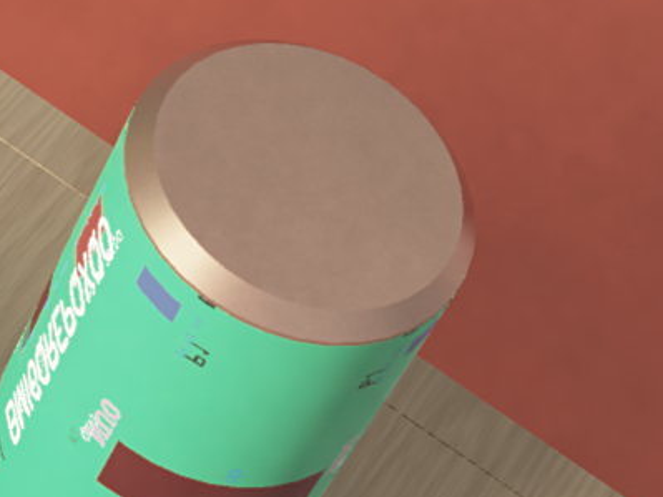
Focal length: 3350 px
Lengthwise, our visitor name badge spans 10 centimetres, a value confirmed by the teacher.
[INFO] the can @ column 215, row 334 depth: 58 centimetres
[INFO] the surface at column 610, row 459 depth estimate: 107 centimetres
